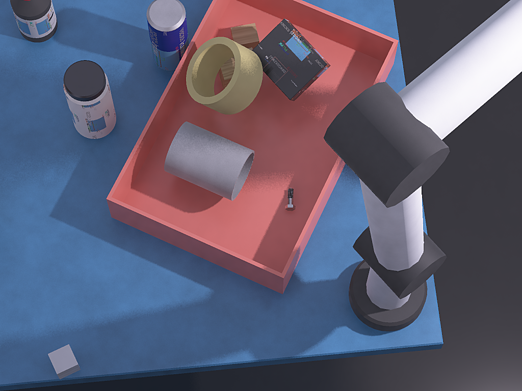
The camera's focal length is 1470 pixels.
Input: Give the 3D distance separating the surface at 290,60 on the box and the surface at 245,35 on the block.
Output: 11 cm
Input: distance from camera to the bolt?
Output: 202 cm
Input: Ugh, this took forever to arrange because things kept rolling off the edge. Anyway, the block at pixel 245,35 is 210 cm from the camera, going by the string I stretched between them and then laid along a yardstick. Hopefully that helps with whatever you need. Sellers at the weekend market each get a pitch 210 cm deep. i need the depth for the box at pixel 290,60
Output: 202 cm
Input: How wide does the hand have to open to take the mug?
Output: 7 cm
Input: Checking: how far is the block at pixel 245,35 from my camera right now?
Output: 210 cm
